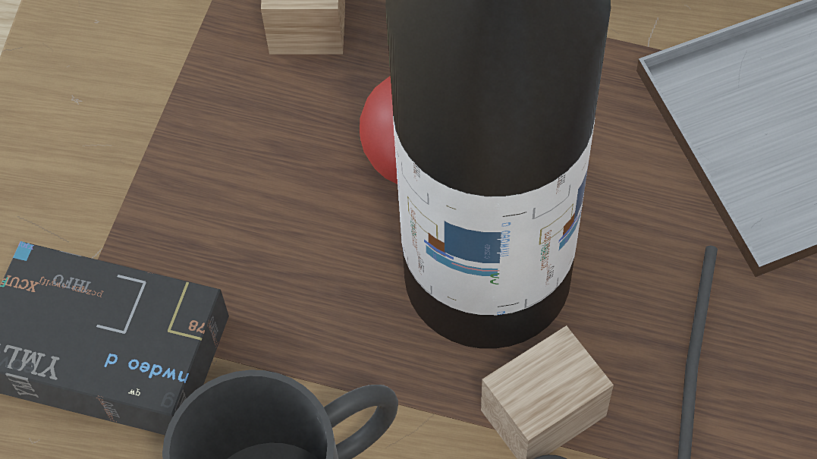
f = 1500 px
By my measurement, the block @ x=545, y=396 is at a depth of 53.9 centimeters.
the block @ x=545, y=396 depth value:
53.9 centimeters.
